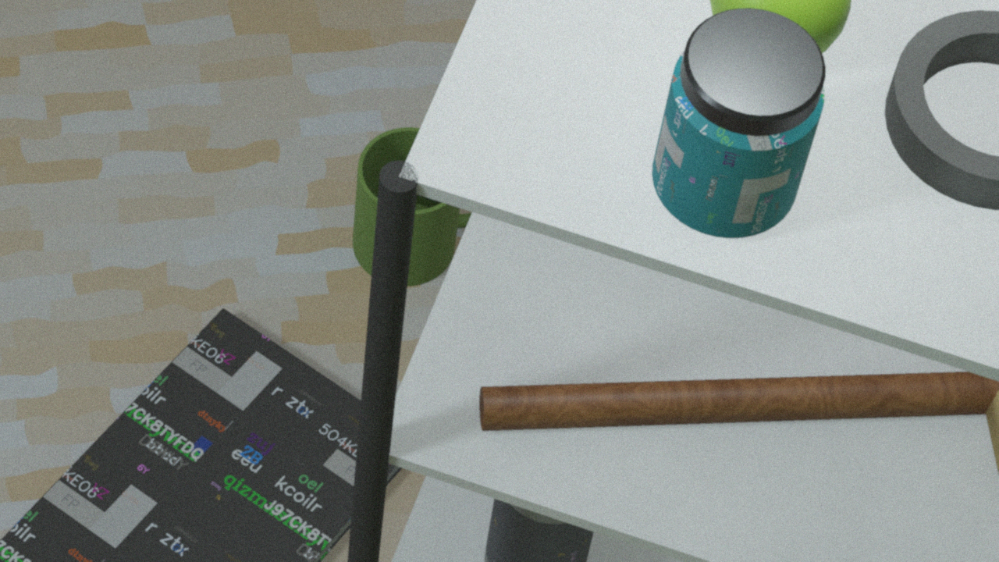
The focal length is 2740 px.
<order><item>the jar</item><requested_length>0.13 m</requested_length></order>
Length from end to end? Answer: 0.11 m
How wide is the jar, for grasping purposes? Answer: 0.07 m
